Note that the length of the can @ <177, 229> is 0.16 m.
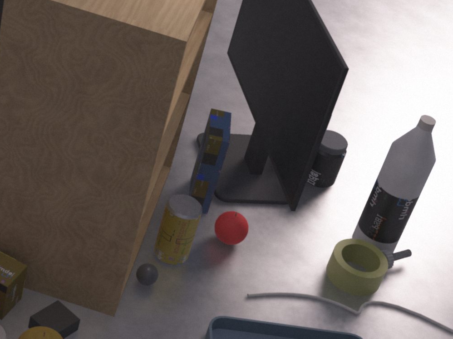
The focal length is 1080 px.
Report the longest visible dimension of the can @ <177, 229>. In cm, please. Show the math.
Physical span = 16.0 cm (as stated)
So the length is 16.0 cm.
